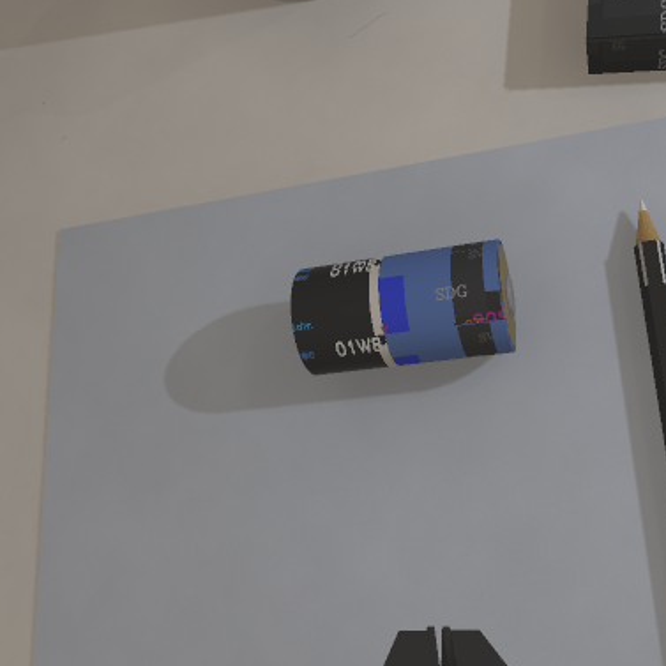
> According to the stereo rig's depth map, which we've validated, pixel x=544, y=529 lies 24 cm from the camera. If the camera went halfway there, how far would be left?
12 cm
